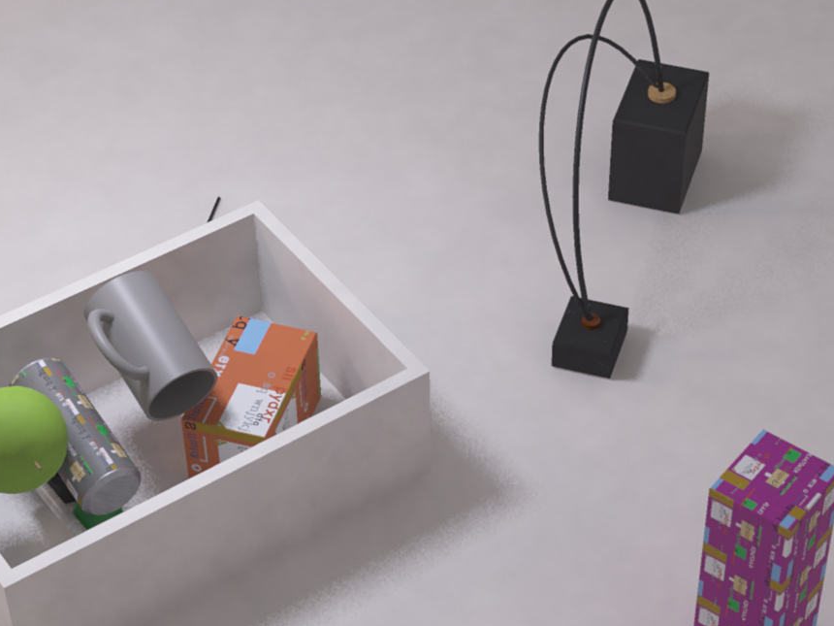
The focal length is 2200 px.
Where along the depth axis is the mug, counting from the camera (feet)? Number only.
5.7
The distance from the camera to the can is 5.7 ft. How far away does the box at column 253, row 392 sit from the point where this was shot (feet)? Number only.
5.9
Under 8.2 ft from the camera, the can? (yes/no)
Yes.
